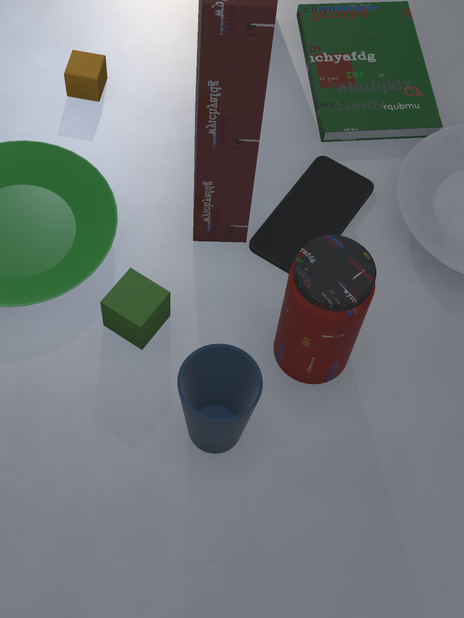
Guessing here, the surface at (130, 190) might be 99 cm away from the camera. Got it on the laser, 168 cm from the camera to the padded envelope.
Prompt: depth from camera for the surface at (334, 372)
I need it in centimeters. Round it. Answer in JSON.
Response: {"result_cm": 81}

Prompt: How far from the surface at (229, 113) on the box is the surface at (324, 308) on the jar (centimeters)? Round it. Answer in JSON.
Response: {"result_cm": 18}

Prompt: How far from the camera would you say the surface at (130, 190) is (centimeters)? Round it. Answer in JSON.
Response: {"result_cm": 93}

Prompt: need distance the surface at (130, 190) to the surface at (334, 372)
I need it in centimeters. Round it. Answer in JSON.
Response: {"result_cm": 29}

